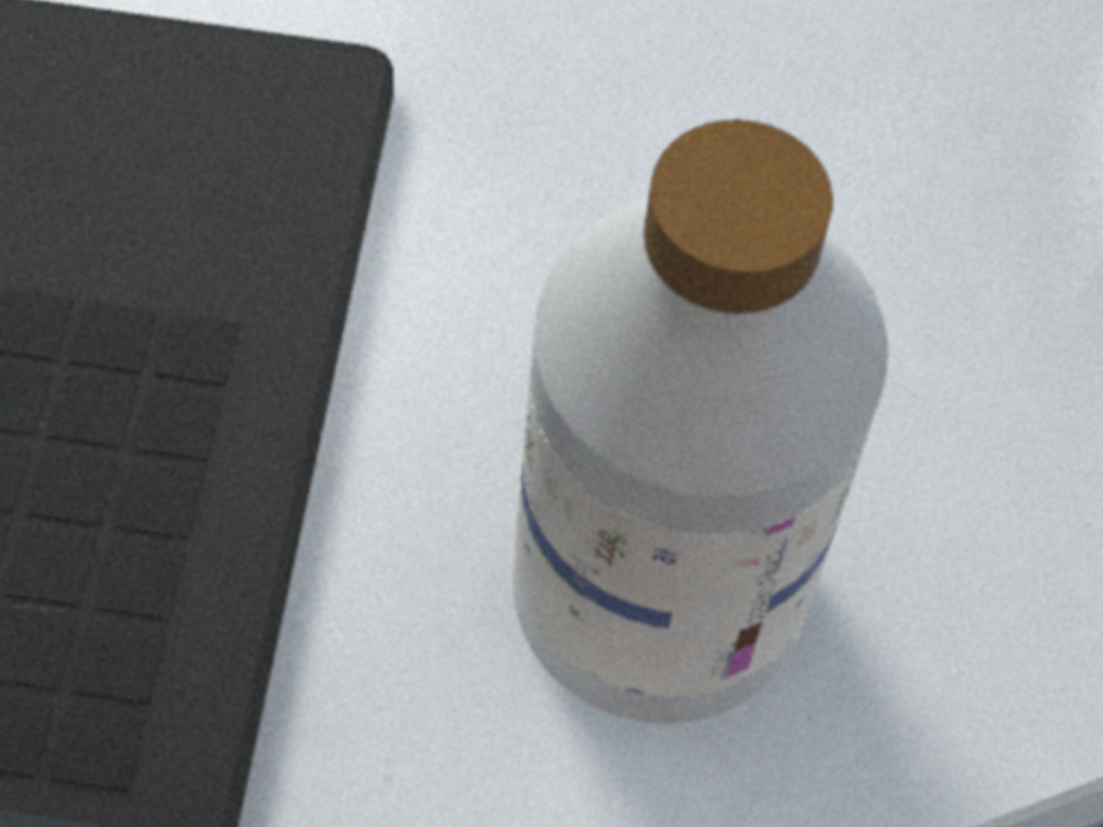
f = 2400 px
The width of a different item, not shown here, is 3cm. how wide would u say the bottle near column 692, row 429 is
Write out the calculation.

Depth ≈ 42.6 cm
Endpoints: (530, 365), (853, 473)
Size in pixels = √((853 - 530)² + (473 - 365)²) = 341 px
Actual size = depth · size in pixels / focal length = 42.6 · 341 / 2400 = 6.1 cm
